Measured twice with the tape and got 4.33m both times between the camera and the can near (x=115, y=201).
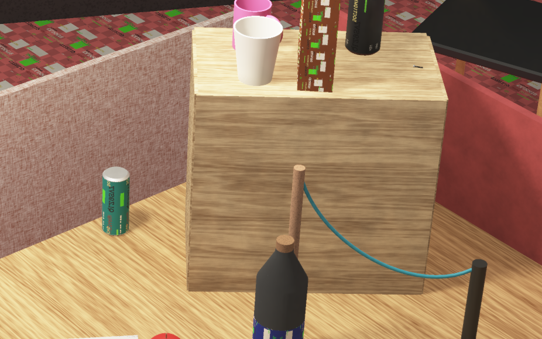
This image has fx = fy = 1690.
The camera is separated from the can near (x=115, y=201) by 4.33m.
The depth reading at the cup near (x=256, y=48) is 3.9m.
